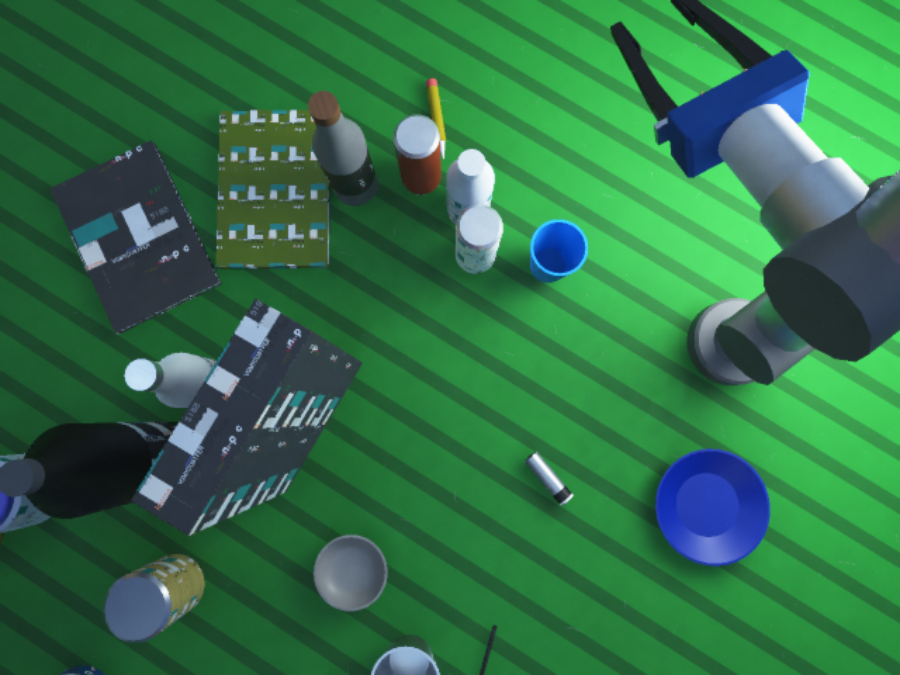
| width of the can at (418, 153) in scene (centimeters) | 4.9 |
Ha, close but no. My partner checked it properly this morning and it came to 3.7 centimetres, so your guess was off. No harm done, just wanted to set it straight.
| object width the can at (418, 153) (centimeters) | 3.7 |
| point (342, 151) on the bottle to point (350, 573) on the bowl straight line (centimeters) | 38.3 |
